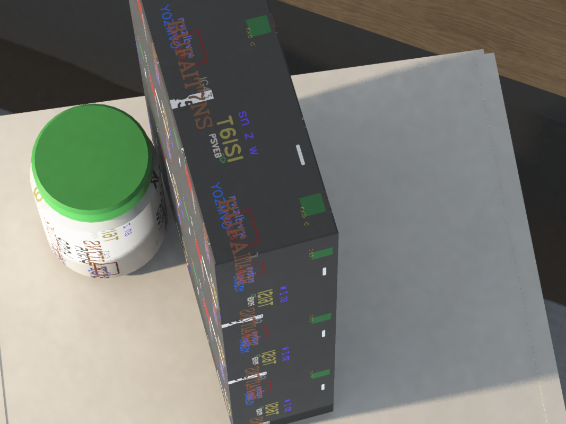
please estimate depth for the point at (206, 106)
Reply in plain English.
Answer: The point at (206, 106) is at a depth of 102.8 centimeters.
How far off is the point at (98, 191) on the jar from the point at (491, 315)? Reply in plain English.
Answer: The distance from the point at (98, 191) on the jar to the point at (491, 315) is 24.1 centimeters.
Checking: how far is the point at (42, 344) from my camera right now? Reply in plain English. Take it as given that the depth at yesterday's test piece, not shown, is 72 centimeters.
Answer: Measured from the camera, the point at (42, 344) is 128.5 centimeters away.
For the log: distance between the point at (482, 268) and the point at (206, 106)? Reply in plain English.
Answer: Measured point to point, the point at (482, 268) and the point at (206, 106) are 31.9 centimeters apart.
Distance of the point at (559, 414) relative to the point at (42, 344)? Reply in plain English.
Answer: The vector from the point at (42, 344) to the point at (559, 414) has a length of 29.4 centimeters.
